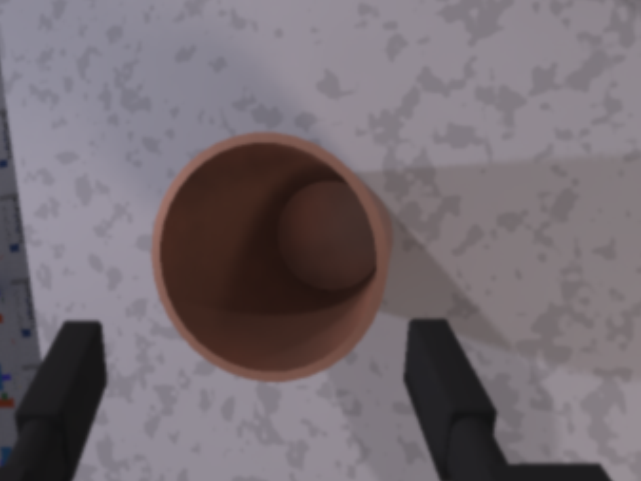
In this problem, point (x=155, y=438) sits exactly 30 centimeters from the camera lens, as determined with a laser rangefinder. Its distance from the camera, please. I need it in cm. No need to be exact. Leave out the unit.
30

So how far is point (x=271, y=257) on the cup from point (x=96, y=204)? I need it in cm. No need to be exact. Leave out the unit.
10

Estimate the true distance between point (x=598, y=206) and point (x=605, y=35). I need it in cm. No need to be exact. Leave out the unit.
6

